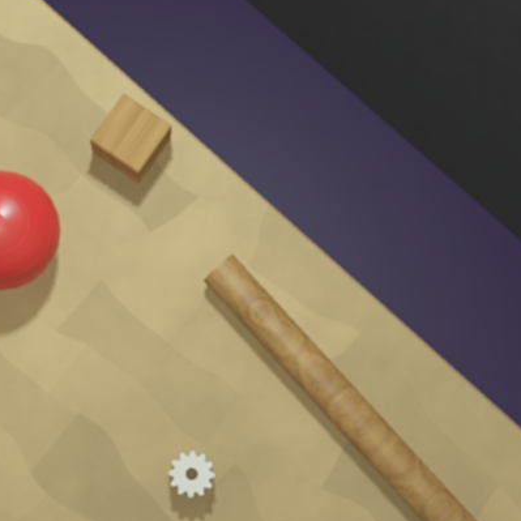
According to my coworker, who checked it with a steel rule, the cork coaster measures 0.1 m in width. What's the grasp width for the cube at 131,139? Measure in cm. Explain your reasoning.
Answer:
Depth ~ 98.6 cm
Endpoints: (104, 119), (157, 157)
Apparent span = sqrt((157 - 104)**2 + (157 - 119)**2) = 65 px
Focal length ~ 1610 px
True span = depth * apparent span / focal length = 98.6 * 65 / 1610 = 4.0 cm
